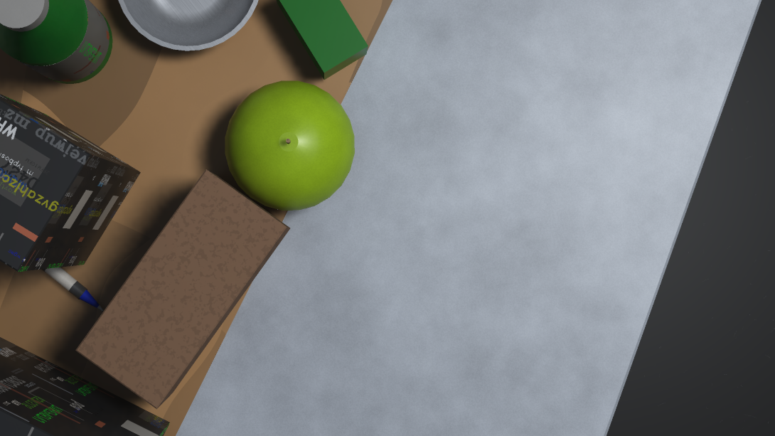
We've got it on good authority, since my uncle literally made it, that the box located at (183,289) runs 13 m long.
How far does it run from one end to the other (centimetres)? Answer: Roughly 13 cm. The 13 m figure must have the wrong number or unit.
